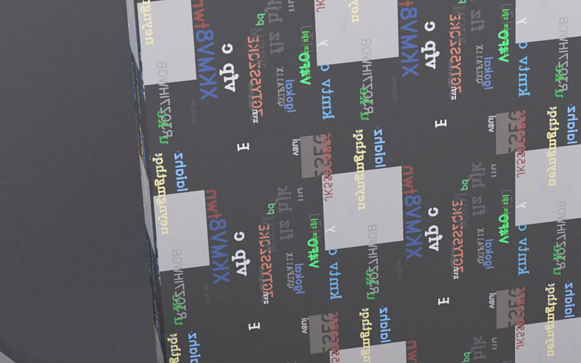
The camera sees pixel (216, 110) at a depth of 78cm.
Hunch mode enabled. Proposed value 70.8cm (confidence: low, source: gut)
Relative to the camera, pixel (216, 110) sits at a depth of 78cm.
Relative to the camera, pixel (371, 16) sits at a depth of 77.7cm.
